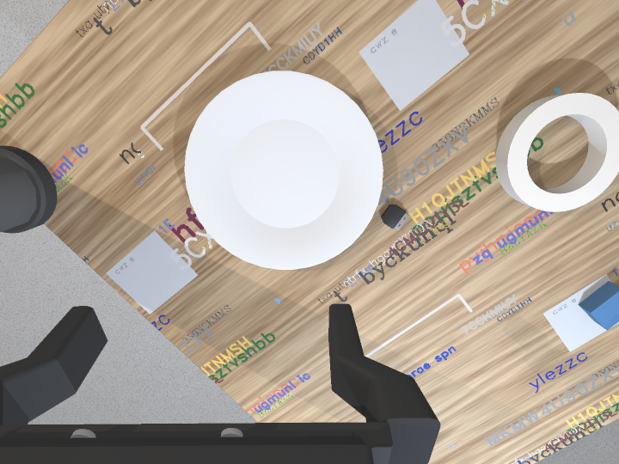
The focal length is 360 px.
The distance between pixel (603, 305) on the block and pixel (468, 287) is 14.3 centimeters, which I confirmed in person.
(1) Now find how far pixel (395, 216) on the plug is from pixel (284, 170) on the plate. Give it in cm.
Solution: 12.6 centimeters.
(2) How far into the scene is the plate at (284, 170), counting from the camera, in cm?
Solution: 36.7 centimeters.
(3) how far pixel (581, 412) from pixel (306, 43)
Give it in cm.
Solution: 55.6 centimeters.
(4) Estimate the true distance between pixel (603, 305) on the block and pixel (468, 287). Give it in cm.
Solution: 14.3 centimeters.
